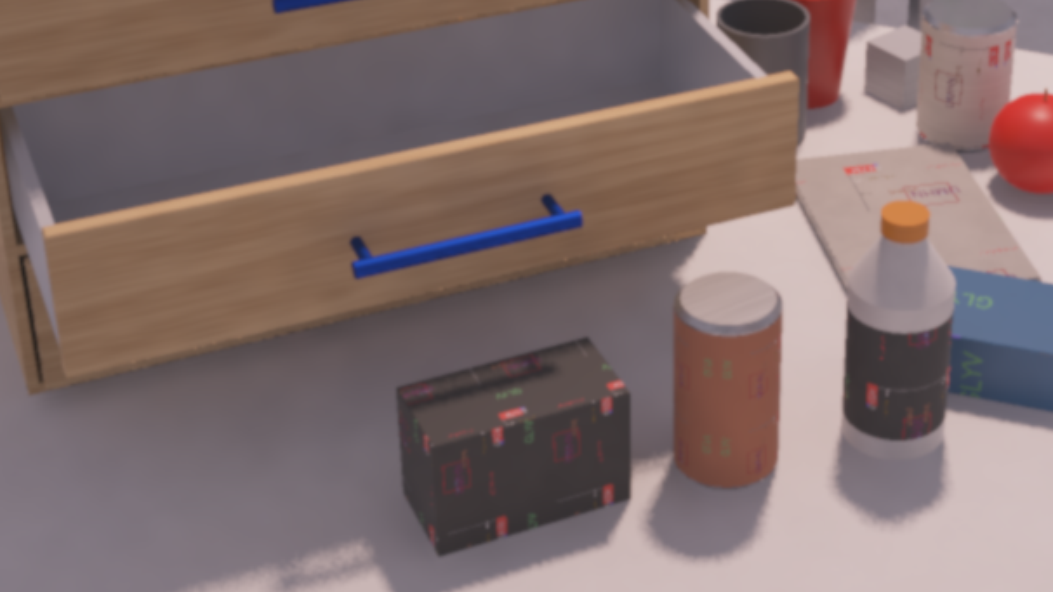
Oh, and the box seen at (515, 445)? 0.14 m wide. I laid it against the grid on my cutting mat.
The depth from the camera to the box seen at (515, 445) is 1.24 m.
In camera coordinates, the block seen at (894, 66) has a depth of 1.74 m.
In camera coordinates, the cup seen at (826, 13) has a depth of 1.7 m.
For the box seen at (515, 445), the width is 0.14 m.
